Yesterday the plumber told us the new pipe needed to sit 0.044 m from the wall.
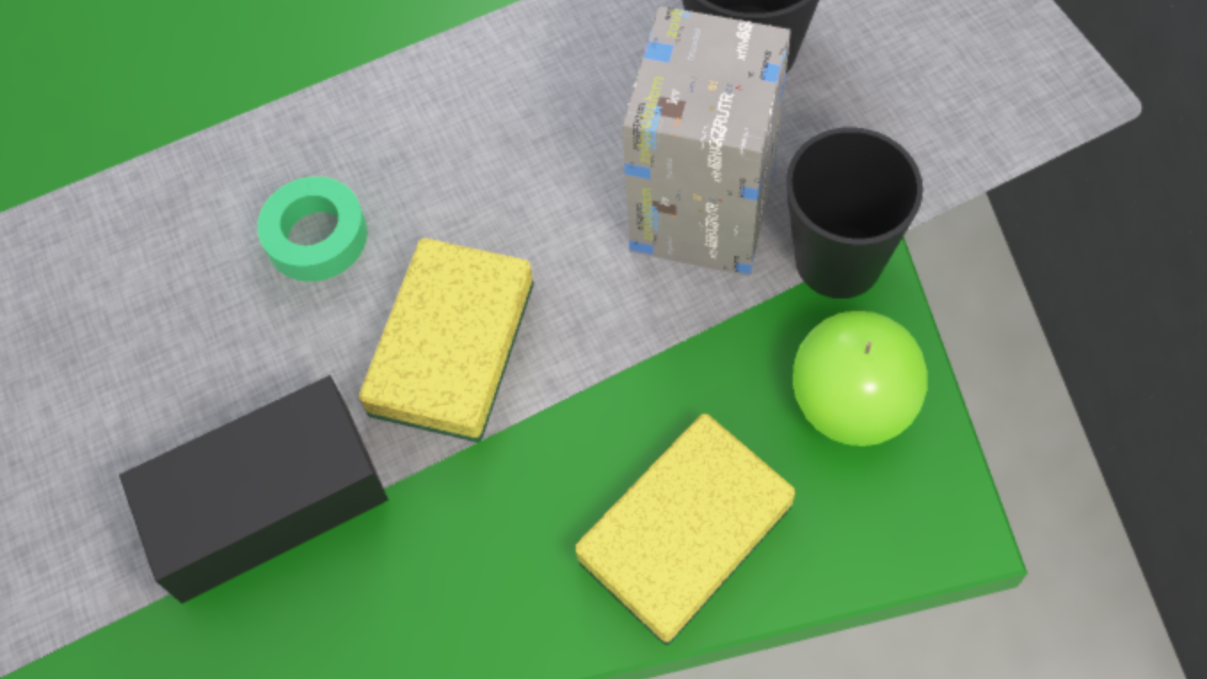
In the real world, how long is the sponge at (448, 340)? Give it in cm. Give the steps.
Distance from the camera ≈ 71.9 cm
Edges: (417, 426), (476, 249)
Size in pixels = √((476 − 417)² + (426 − 249)²) = 187 px
Focal length ≈ 1380 px
Actual size = distance from the camera × size in pixels ÷ focal length = 71.9 × 187 ÷ 1380 = 9.7 cm
